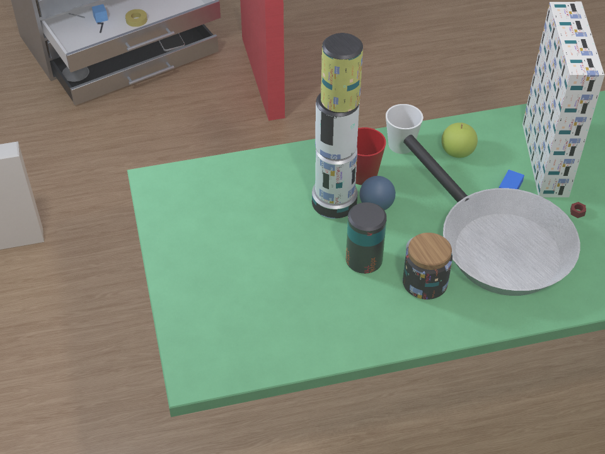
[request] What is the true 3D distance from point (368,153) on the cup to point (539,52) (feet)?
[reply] 1.2 feet.
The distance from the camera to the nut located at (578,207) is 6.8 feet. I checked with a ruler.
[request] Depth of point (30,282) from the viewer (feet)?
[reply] 10.1 feet.
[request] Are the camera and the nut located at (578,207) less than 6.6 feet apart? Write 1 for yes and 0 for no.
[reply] 0
